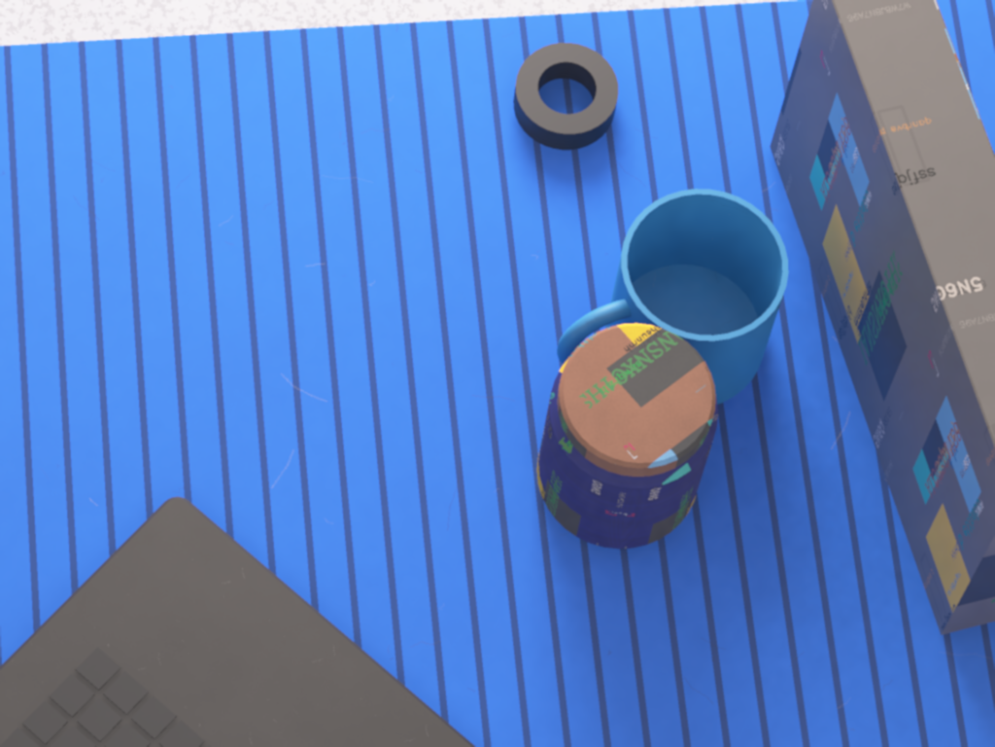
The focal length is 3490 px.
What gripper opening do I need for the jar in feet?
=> Around 0.3 feet, I'd say.
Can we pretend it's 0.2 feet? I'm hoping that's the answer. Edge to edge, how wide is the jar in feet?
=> Looks like 0.3 feet.
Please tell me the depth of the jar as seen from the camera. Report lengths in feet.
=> Looks like 5.6 feet.
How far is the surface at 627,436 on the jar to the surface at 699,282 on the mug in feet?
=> The distance is about 0.6 feet.
